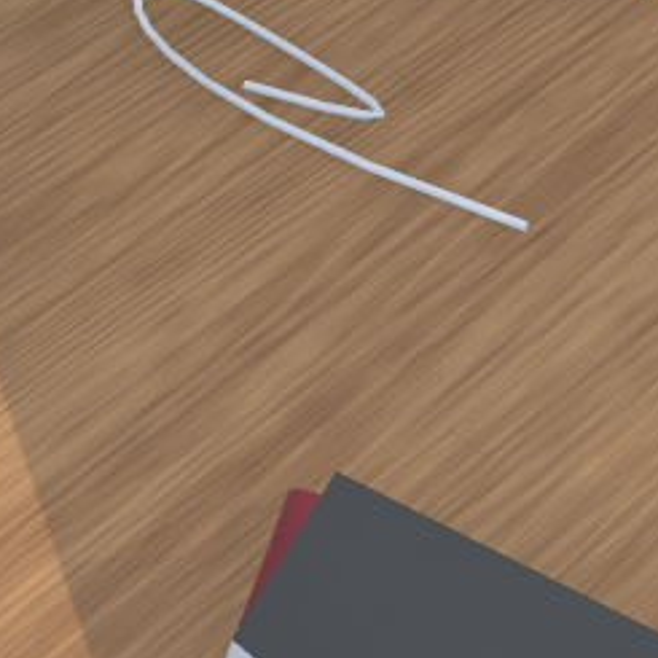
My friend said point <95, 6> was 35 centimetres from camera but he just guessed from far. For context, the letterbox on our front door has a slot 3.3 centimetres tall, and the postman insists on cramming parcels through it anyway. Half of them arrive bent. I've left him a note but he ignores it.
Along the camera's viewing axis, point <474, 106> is 32.4 centimetres out.
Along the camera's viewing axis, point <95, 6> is 37.9 centimetres out.
